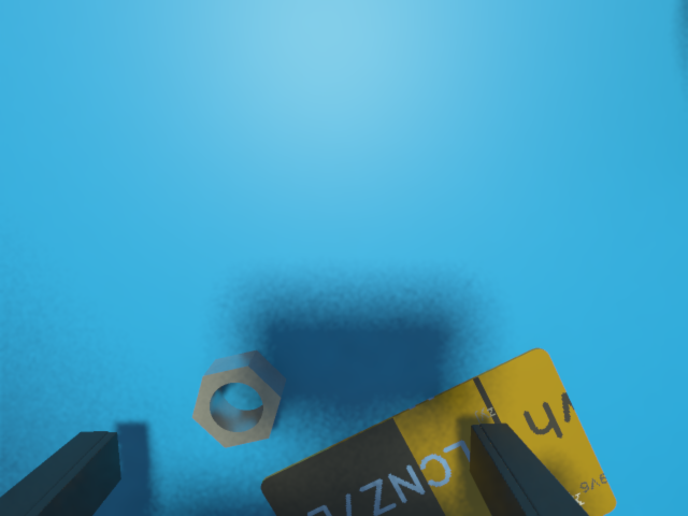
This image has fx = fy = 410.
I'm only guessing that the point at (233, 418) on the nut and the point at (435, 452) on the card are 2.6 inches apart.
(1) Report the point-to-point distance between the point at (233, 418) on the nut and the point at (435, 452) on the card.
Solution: Approximately 2.2 inches.
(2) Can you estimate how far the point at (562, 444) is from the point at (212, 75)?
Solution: About 5.2 inches, straight-line.
